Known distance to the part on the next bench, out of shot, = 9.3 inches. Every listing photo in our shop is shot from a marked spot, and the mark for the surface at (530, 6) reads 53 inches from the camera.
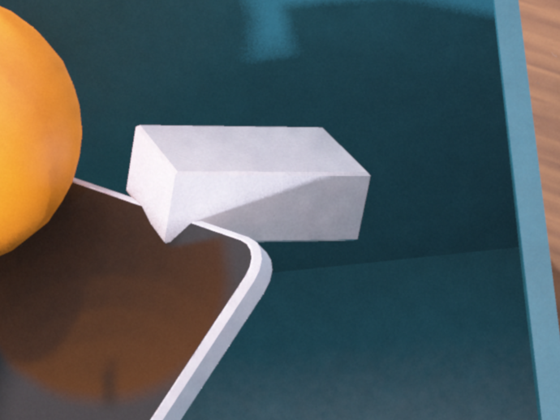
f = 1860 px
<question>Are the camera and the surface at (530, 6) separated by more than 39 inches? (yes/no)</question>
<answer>yes</answer>
